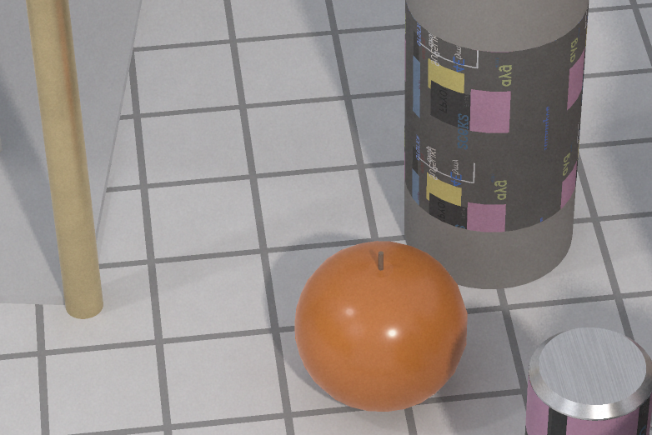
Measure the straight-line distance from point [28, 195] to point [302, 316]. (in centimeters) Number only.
20.8
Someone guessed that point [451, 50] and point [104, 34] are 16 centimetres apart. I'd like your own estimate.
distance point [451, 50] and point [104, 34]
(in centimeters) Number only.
30.8
